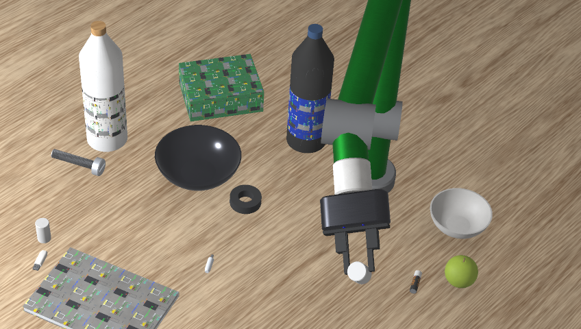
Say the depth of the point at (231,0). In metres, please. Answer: 2.99
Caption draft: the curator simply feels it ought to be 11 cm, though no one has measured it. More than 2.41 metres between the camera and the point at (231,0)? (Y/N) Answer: Y
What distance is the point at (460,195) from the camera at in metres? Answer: 2.52
